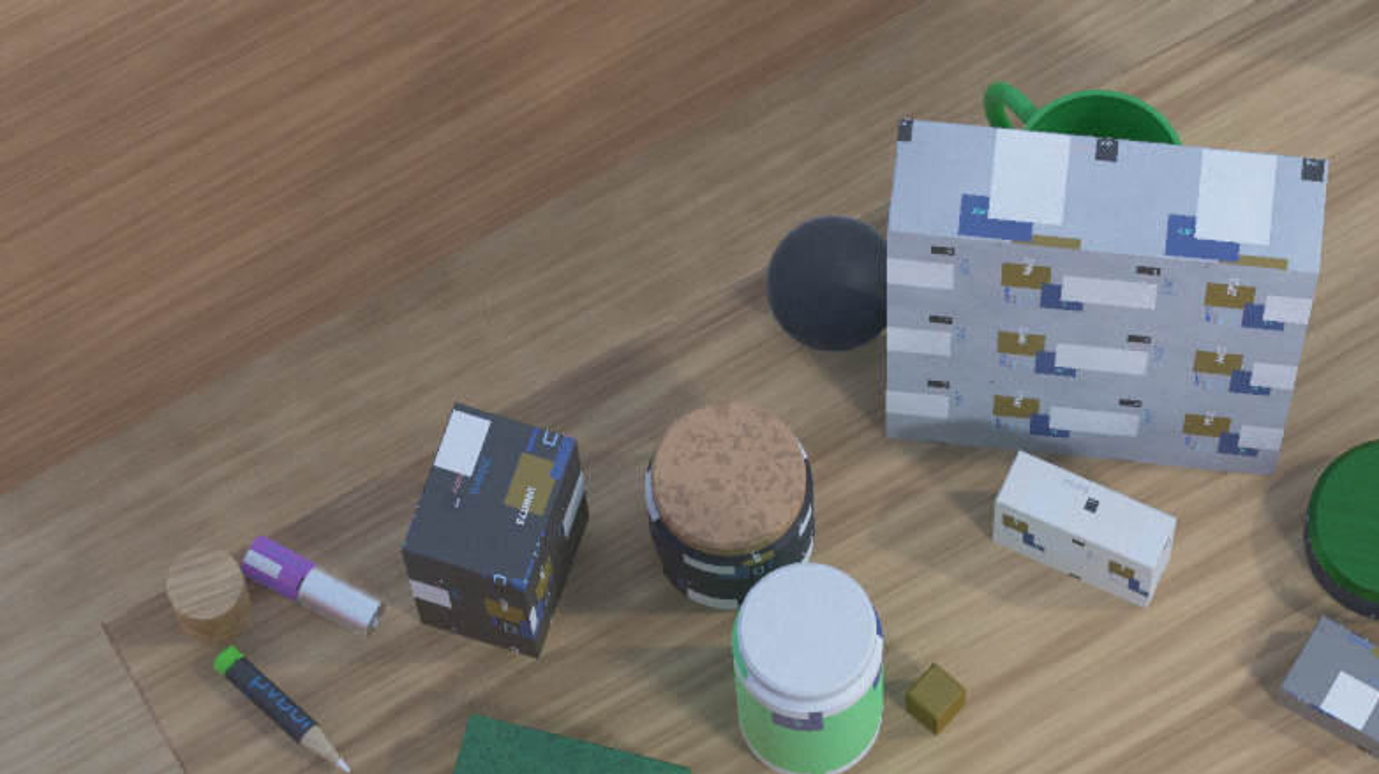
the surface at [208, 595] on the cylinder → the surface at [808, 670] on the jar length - 1 ft
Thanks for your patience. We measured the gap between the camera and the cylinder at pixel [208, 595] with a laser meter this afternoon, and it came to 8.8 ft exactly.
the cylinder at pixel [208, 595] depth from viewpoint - 8.8 ft
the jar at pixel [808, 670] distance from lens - 8.4 ft
